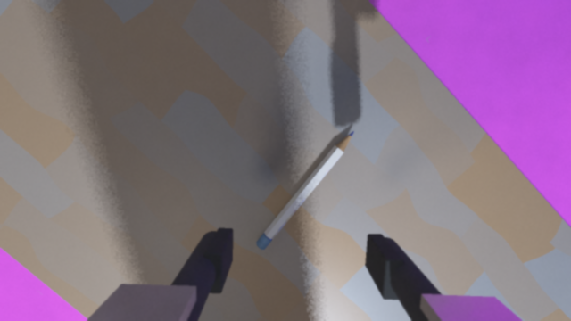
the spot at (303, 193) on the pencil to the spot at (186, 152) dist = 3 inches
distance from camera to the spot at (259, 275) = 8.5 inches
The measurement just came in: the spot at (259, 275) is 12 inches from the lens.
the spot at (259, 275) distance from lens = 12 inches
